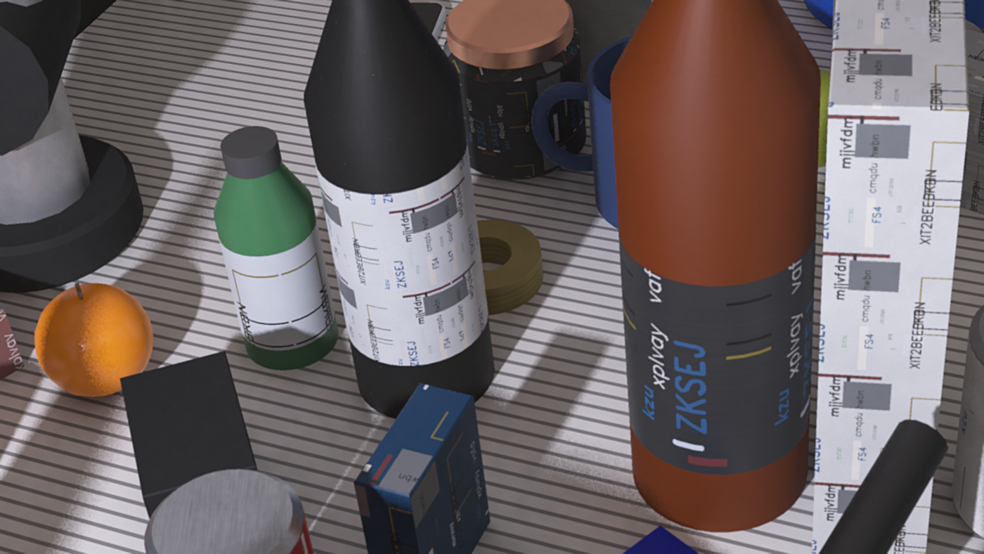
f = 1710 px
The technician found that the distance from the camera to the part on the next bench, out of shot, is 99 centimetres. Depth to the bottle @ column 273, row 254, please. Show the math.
Physical span ≈ 5.2 cm
Edge pixels: (223, 257), (320, 237)
Span in the image = √((320 - 223)² + (257 - 237)²) = 99 px
Distance from the camera = focal length × physical span / span in the image = 1710 × 5.2 / 99 = 89.8 cm
